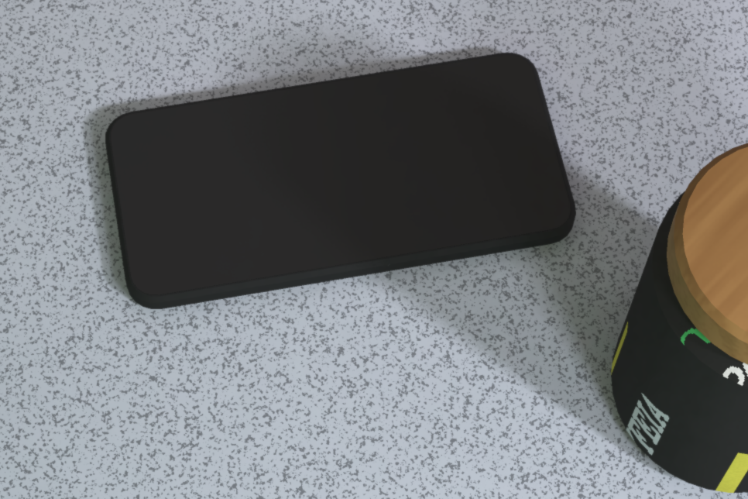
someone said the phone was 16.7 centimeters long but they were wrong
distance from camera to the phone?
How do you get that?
Physical size ≈ 14.7 cm
Opposite edges: (116, 215), (556, 141)
Size in pixels = √((556 - 116)² + (215 - 141)²) = 446 px
Focal length ≈ 1800 px
Distance from the camera = focal length · physical size / size in pixels = 1800 · 14.7 / 446 = 59.3 cm
